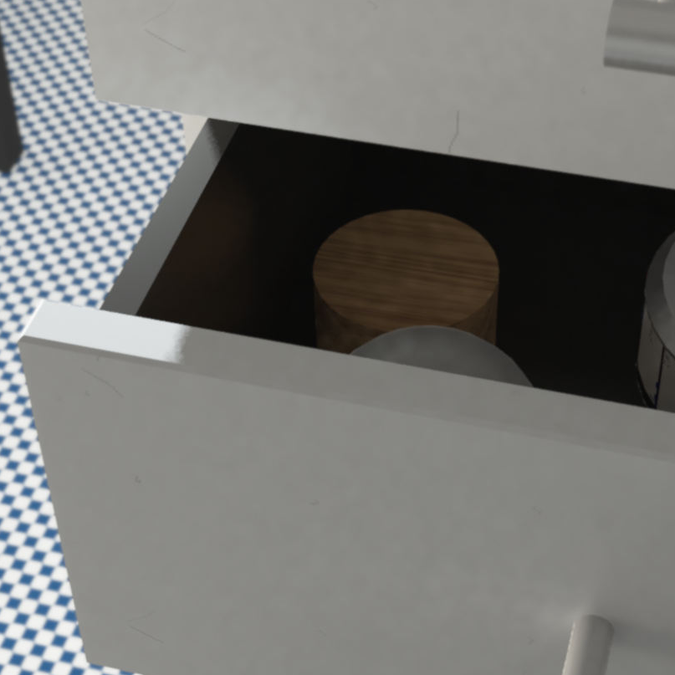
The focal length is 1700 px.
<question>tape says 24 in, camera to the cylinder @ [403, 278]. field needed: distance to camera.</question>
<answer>24 in</answer>
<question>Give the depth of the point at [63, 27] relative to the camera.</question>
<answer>158 in</answer>
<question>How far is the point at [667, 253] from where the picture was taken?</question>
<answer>23.6 in</answer>
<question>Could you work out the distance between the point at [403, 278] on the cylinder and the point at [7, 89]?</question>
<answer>119.6 in</answer>
